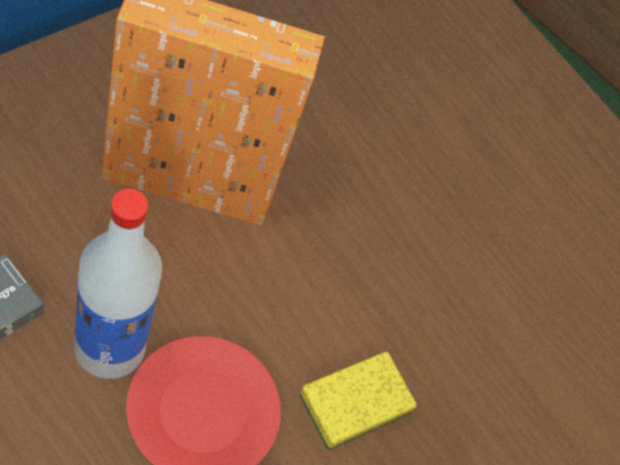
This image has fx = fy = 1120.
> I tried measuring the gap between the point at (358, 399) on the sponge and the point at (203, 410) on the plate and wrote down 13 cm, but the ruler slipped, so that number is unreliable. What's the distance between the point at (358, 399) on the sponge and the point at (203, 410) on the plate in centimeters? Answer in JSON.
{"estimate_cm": 17}
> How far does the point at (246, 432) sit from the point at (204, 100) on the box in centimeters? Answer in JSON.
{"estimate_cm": 35}
